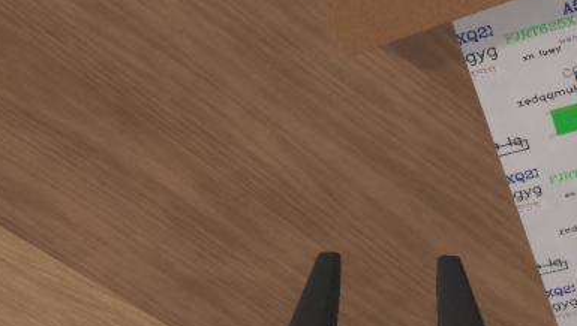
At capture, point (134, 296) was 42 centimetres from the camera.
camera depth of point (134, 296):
42 centimetres.
